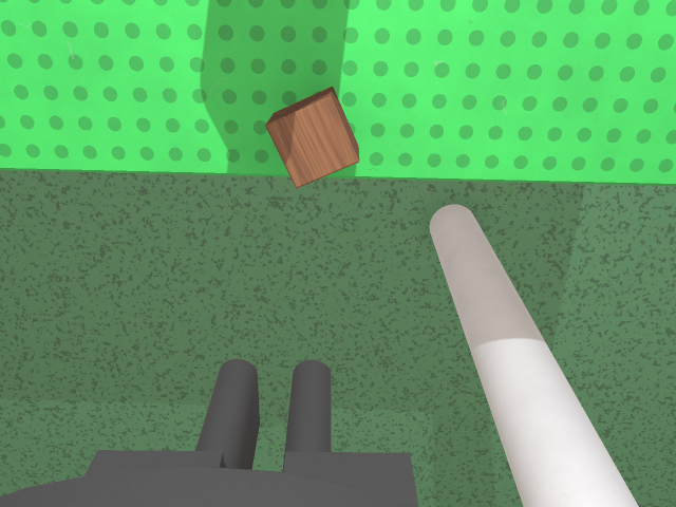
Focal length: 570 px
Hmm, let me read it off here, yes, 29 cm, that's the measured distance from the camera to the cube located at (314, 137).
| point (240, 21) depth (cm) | 30.2 |
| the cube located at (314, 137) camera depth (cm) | 29 |
